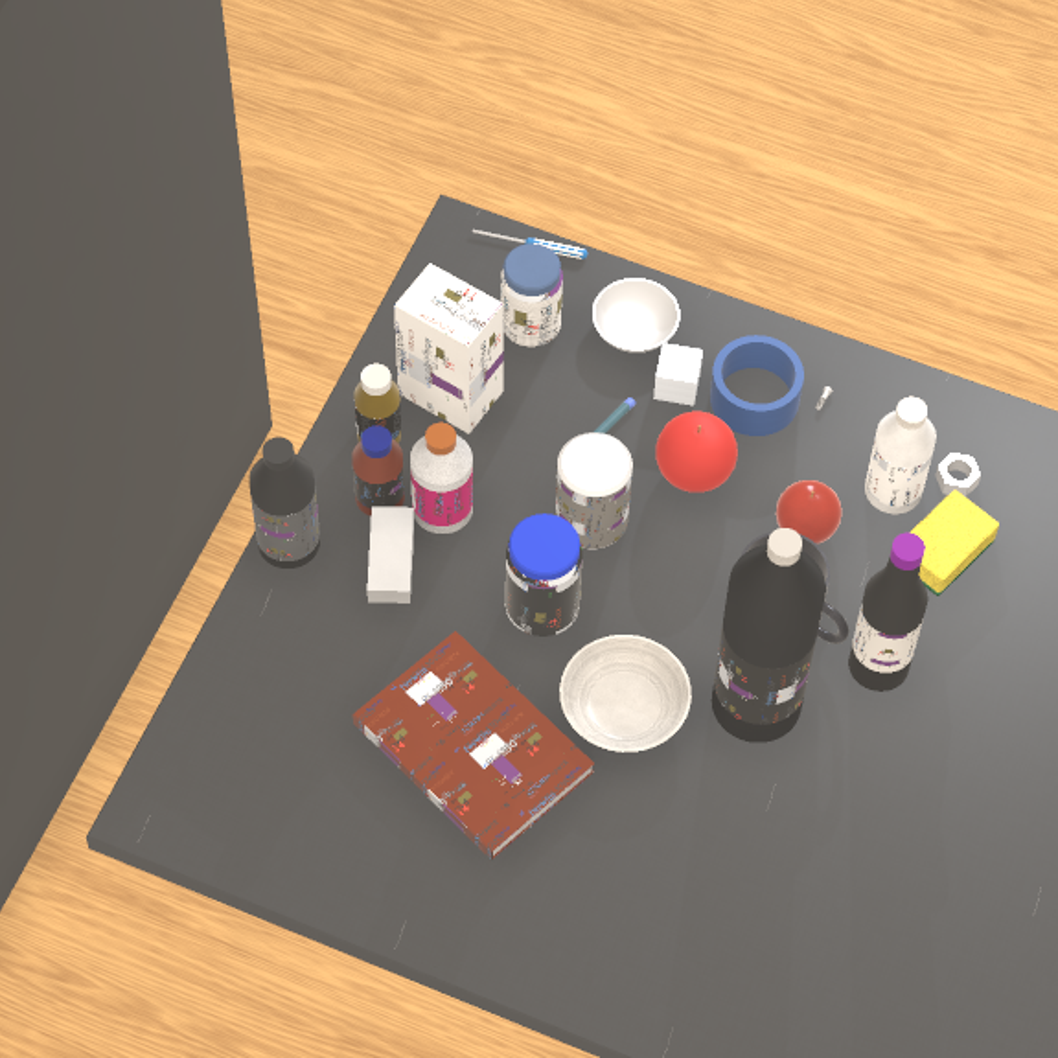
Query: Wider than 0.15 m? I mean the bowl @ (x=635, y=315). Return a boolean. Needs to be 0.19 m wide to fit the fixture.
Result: False
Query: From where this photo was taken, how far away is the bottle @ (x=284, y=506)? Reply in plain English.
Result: Depth: 2.75 m.
